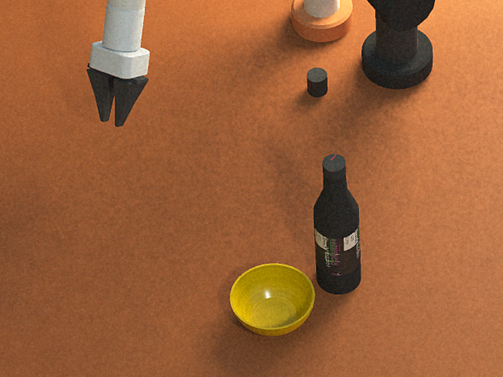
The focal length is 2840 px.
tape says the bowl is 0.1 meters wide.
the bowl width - 0.1 meters
